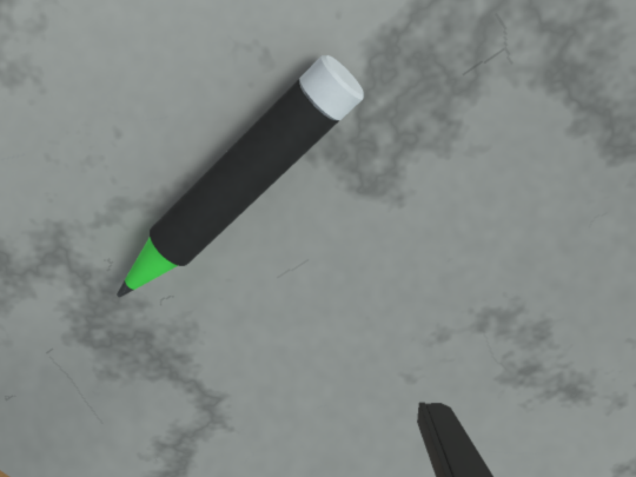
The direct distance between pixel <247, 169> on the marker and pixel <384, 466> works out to 15.4 cm.
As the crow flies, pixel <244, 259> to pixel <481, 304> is 8.2 cm.
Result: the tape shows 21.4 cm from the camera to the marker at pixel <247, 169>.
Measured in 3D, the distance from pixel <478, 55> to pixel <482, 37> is 0.5 cm.
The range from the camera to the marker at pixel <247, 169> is 21.4 cm.
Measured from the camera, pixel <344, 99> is 20.4 cm away.
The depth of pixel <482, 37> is 21.5 cm.
